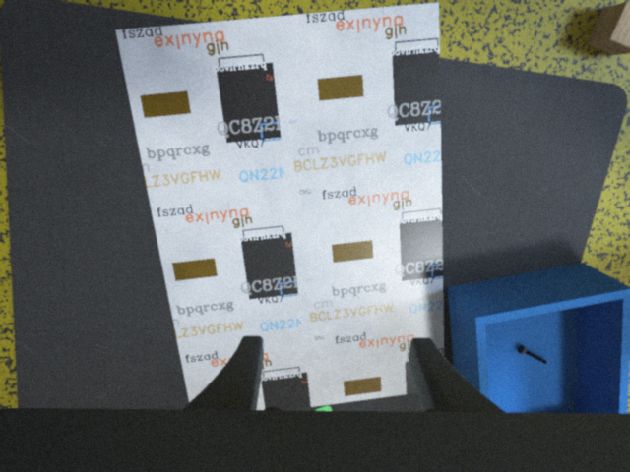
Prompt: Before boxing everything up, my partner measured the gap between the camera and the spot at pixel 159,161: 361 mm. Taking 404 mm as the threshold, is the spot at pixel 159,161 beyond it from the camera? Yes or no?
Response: No.

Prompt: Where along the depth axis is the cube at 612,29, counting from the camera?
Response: 340 mm.

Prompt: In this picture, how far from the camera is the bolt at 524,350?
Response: 424 mm.

